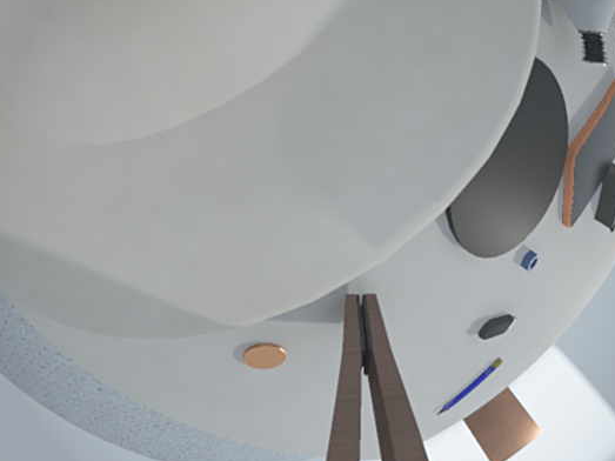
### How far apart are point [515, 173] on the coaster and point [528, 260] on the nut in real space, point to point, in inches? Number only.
2.9

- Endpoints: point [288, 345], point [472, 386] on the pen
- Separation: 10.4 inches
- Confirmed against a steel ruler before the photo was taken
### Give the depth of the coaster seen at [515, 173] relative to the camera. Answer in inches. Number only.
3.2

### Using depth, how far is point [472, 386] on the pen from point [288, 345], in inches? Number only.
10.4

